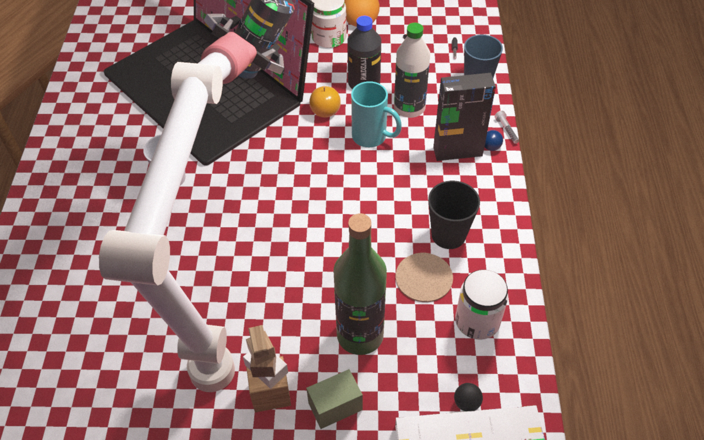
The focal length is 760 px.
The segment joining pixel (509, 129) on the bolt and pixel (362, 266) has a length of 22.8 inches.
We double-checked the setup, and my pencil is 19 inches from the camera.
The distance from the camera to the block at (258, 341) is 40.5 inches.
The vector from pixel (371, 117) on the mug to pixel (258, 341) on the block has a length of 21.5 inches.
